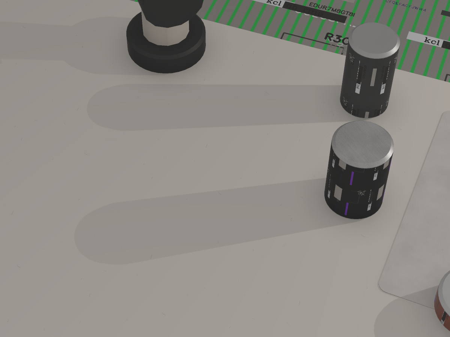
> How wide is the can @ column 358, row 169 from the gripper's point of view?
0.072 meters
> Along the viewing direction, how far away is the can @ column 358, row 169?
1.153 meters
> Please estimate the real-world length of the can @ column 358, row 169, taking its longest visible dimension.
0.126 meters
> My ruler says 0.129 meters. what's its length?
0.129 meters
